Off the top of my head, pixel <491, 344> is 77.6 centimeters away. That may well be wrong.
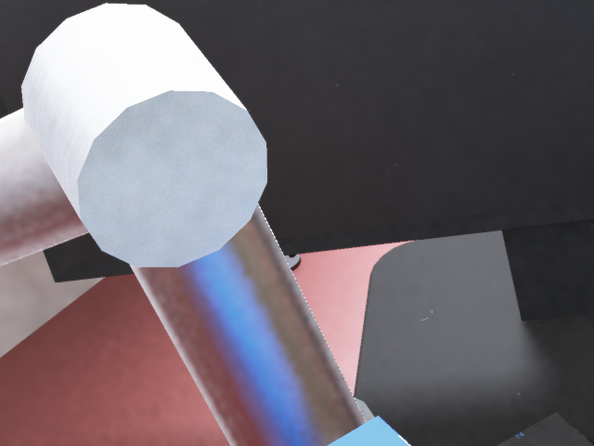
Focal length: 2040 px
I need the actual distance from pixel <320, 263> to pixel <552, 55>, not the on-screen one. 24.5 centimeters
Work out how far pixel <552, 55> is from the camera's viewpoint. 90.8 centimeters
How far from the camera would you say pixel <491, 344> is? 100.6 centimeters
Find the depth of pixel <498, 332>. 101.2 centimeters
